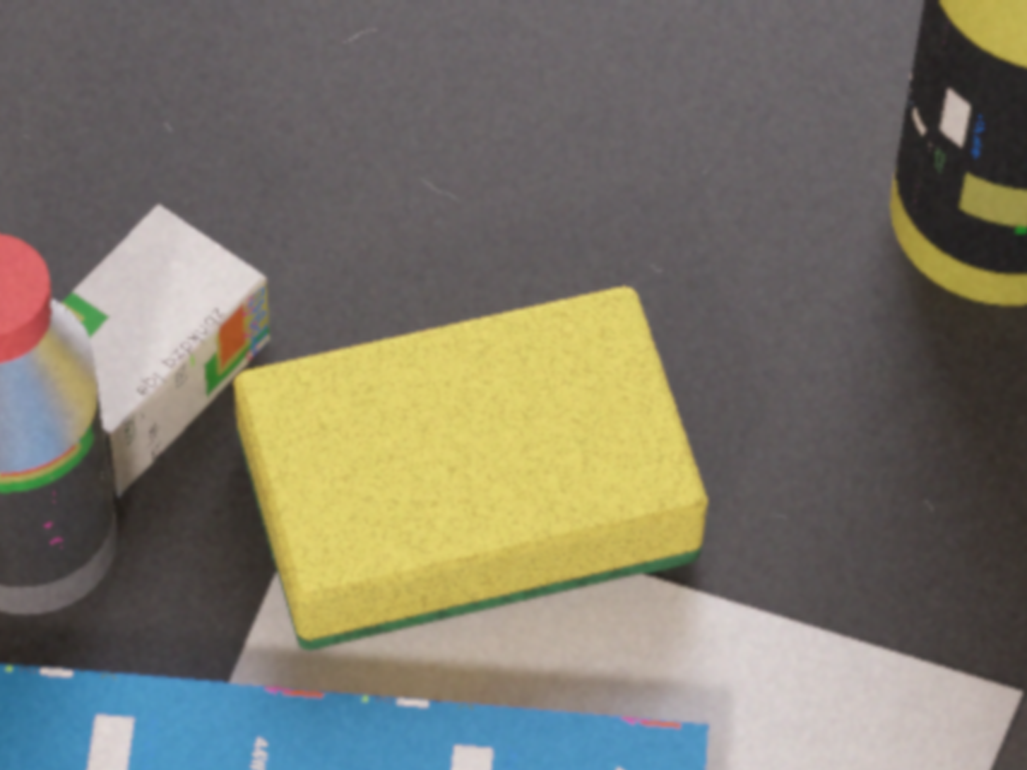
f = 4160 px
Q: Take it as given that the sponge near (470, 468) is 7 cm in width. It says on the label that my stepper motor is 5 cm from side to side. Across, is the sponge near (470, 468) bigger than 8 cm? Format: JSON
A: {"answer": false}
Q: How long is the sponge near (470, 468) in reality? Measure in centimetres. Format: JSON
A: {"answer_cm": 10}
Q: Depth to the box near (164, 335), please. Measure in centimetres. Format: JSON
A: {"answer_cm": 102}
